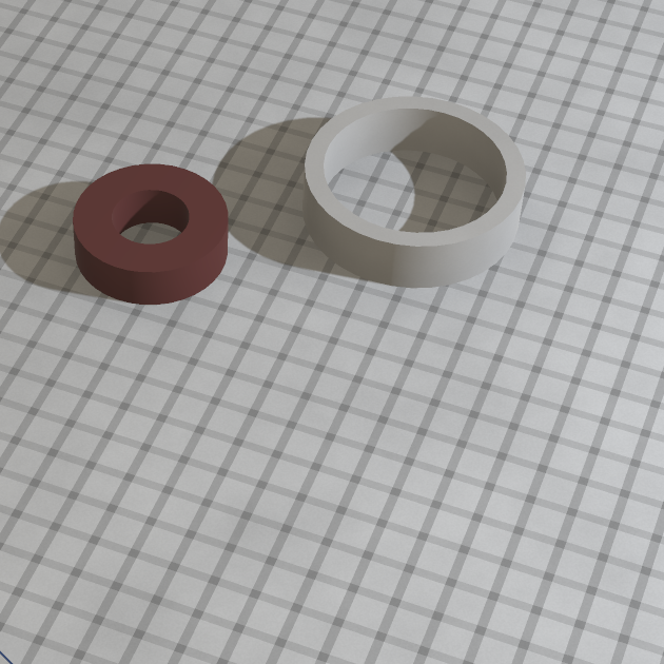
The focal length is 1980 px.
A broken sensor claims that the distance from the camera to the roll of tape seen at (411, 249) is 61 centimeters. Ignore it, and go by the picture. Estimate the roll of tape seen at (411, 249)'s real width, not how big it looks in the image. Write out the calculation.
Depth ≈ 81.4 cm
Opposite edges: (304, 182), (522, 202)
Size in pixels = sqrt((522 - 304)^2 + (202 - 182)^2) = 219 px
Physical size = depth * size in pixels / focal length = 81.4 * 219 / 1980 = 9.0 cm
